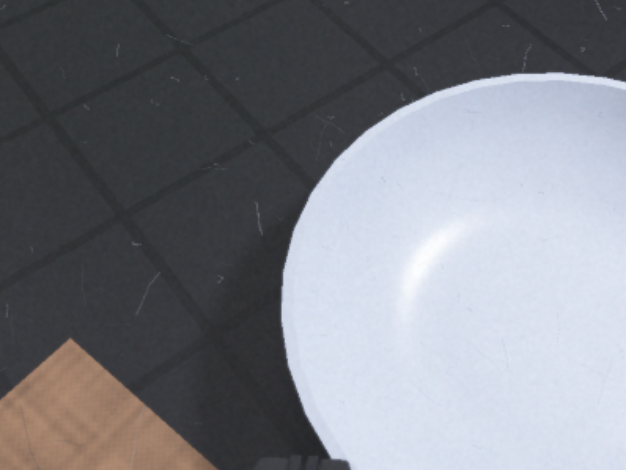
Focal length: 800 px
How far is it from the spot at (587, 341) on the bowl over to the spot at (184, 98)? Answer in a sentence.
Taking depth into account, the spot at (587, 341) on the bowl and the spot at (184, 98) are 16.2 cm apart.
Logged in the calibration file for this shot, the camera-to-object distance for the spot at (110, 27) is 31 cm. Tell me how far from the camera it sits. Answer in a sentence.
Along the camera's viewing axis, the spot at (110, 27) is 31 cm out.
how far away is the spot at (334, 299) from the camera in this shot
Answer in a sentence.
The range from the camera to the spot at (334, 299) is 21.6 cm.
